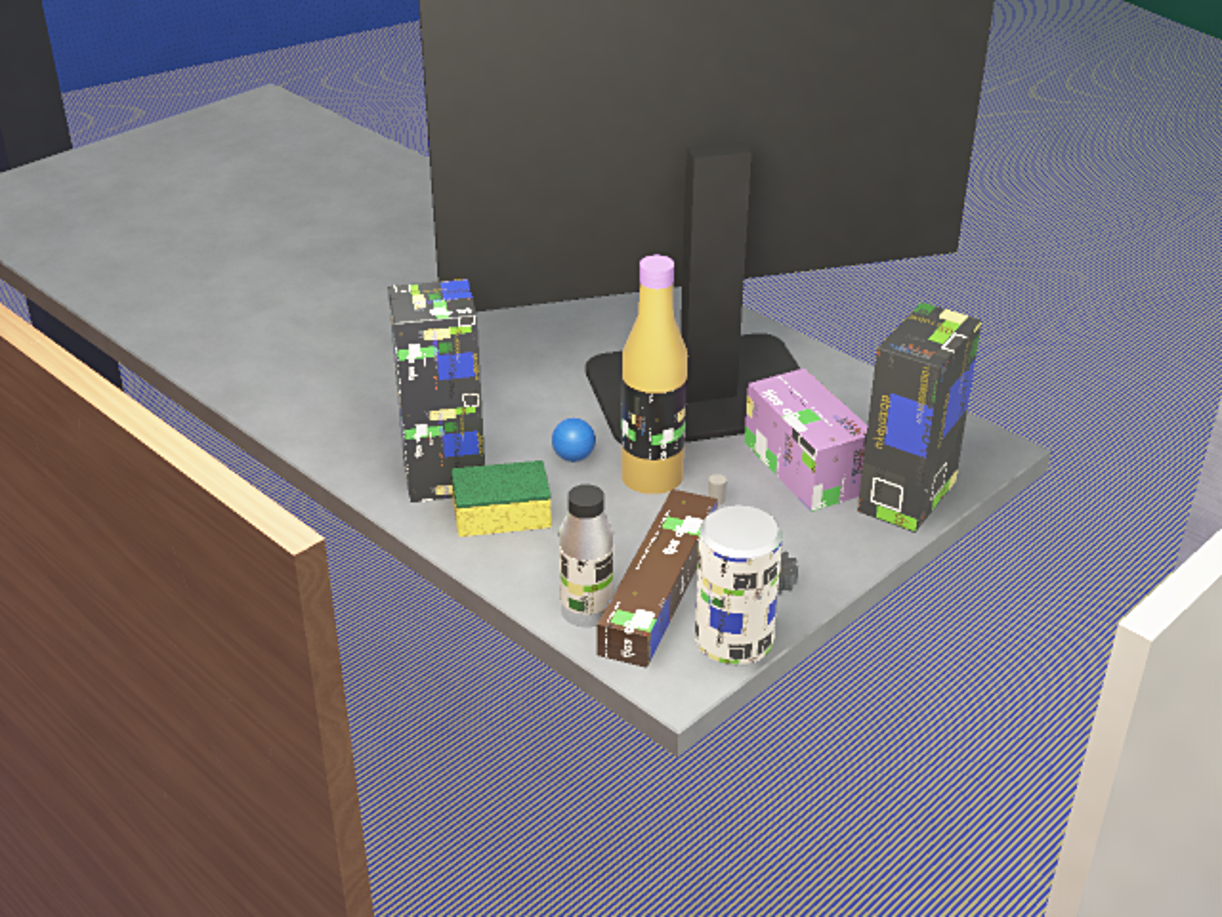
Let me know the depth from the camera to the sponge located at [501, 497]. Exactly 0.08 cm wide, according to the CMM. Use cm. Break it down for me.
0.08 cm can't be right, so I'll go by the picture.
Physical span ≈ 8.4 cm
Edges: (455, 502), (548, 493)
Span in pixels = √((548 - 455)² + (502 - 493)²) = 93 px
Focal length ≈ 1580 px
Depth = focal length × physical span / span in pixels = 1580 × 8.4 / 93 = 142.7 cm
